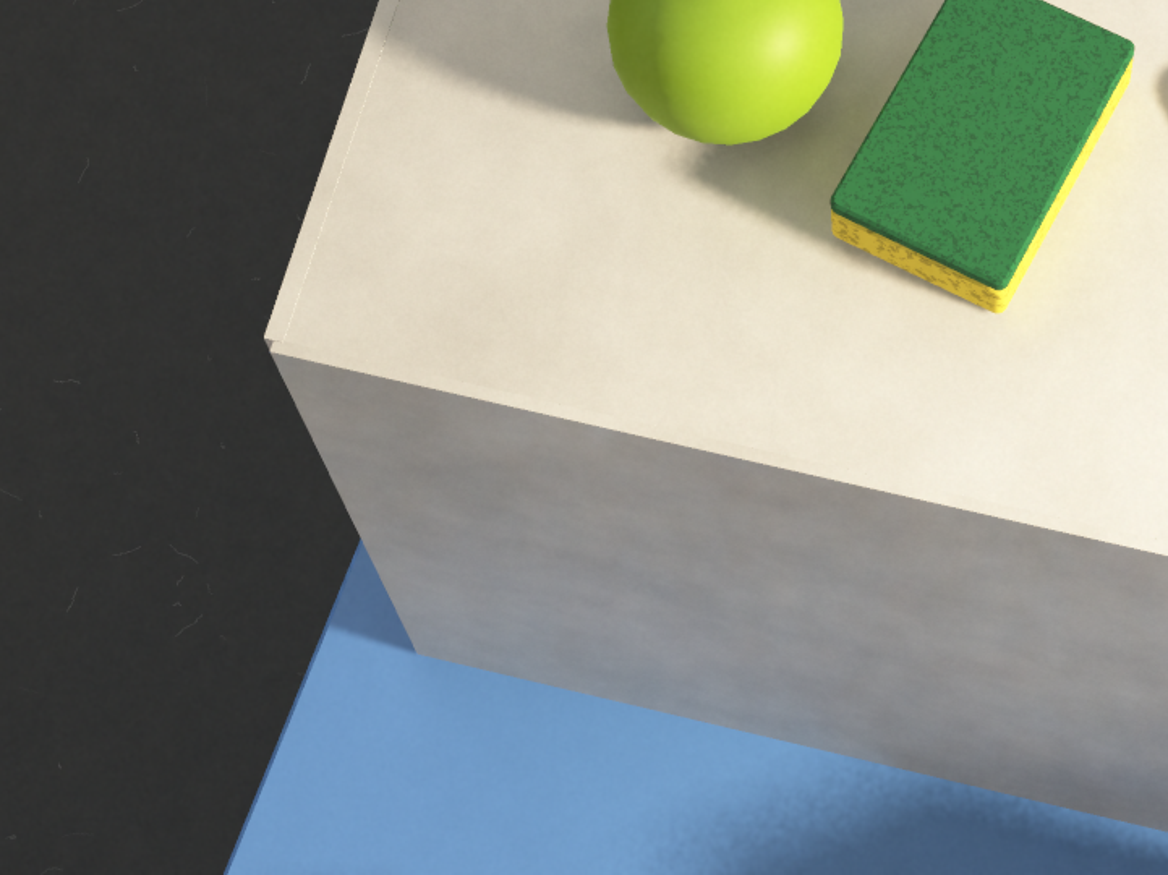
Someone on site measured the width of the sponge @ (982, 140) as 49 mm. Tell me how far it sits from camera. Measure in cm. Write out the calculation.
True span: about 4.9 cm, as given
Edge pixels: (893, 89), (1071, 186)
Span in the image = sqrt((1071 - 893)^2 + (186 - 89)^2) = 203 px
Focal length: about 3230 px
Depth = focal length * true span / span in the image = 3230 * 4.9 / 203 = 78.0 cm
